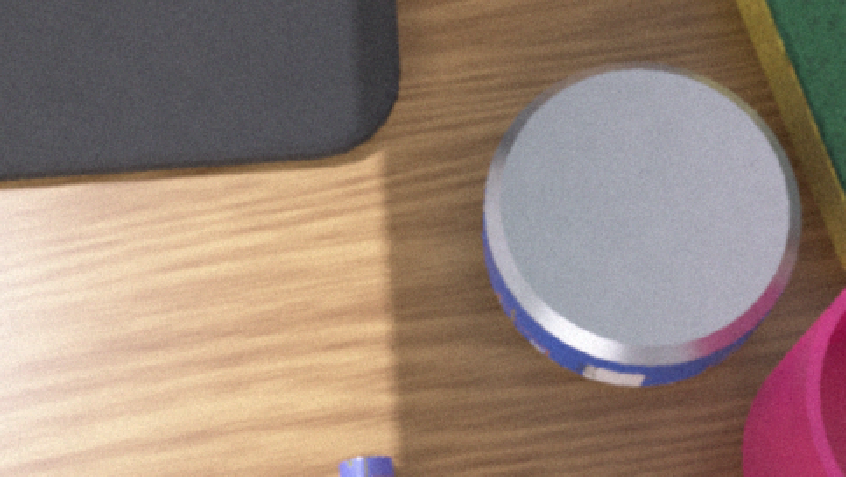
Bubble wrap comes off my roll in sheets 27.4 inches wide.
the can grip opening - 3.3 inches
